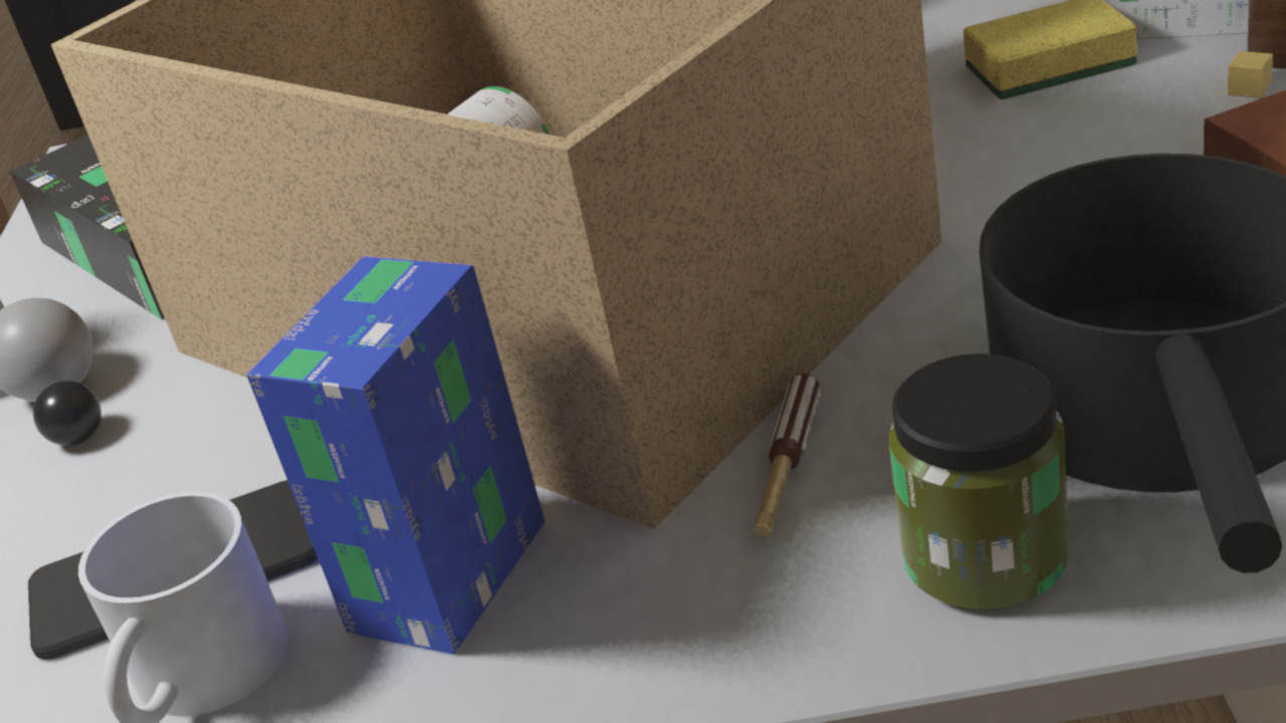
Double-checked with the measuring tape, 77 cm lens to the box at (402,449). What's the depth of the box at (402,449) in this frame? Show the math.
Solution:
Depth ≈ 77.0 cm (from the question)
So the depth is 77.0 cm.
